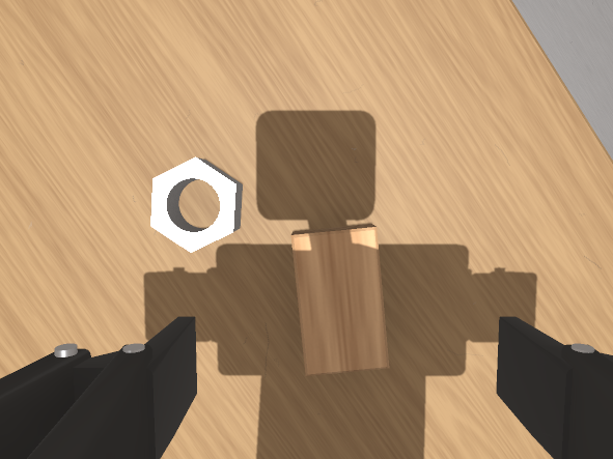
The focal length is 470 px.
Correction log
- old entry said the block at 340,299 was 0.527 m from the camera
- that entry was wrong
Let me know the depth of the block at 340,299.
0.185 m

